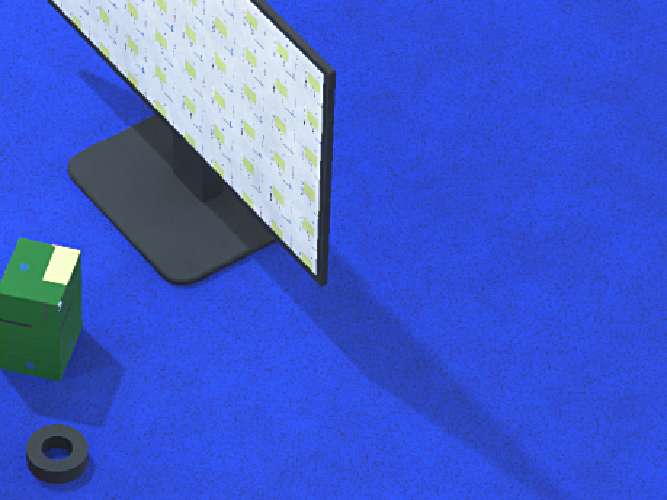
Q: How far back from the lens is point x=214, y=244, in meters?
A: The depth at point x=214, y=244 is 5.24 meters.
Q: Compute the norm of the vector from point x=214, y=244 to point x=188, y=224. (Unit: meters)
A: The vector from point x=214, y=244 to point x=188, y=224 has a length of 0.04 meters.
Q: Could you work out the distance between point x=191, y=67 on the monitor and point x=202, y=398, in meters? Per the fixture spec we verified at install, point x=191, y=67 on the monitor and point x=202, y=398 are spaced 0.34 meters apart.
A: A straight line from point x=191, y=67 on the monitor to point x=202, y=398 would be 0.34 meters long.
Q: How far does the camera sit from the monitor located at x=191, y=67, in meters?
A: Seen from the camera, the monitor located at x=191, y=67 lies at a depth of 5.14 meters.
